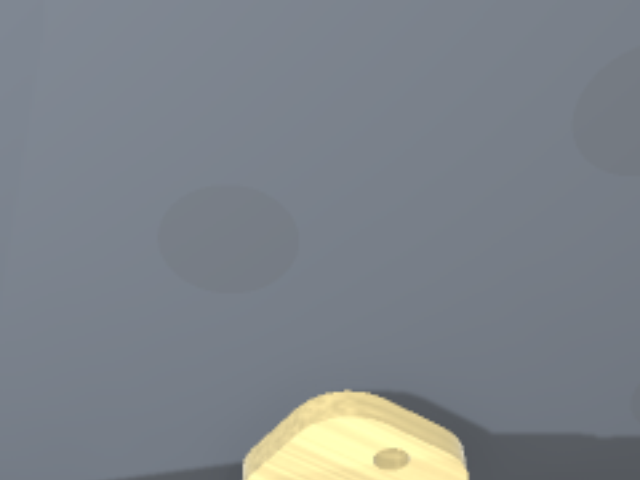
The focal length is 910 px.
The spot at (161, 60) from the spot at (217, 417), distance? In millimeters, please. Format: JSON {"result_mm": 43}
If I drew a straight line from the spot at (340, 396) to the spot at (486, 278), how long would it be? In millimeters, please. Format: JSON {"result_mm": 21}
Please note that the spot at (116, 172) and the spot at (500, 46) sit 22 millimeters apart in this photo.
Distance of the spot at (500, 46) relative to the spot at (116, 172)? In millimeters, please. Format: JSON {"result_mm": 22}
